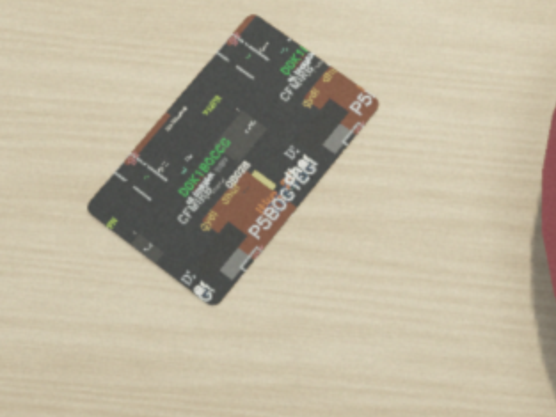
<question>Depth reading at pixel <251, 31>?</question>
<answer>~509 millimeters.</answer>
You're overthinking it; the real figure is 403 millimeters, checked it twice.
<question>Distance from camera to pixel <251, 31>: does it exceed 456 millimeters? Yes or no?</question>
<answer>No.</answer>
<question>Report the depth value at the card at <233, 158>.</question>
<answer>~392 millimeters.</answer>
